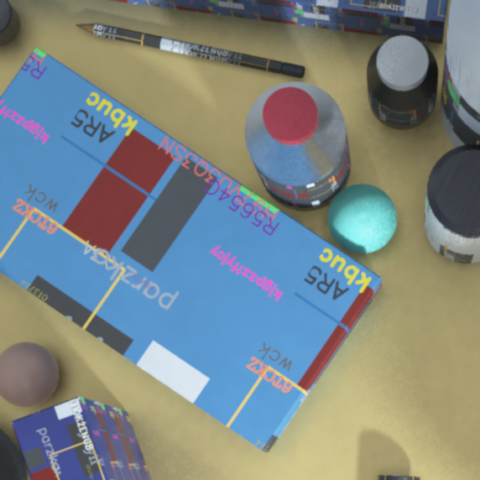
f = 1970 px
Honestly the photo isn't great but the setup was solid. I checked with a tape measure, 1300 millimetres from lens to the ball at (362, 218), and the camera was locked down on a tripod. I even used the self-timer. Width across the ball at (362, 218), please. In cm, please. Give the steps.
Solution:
Depth = 130.0 cm (from the question)
Edges: (327, 218), (396, 218)
Apparent size = 396 - 327 = 69 px
Real size = depth × apparent size / focal length = 130.0 × 69 / 1970 = 4.6 cm
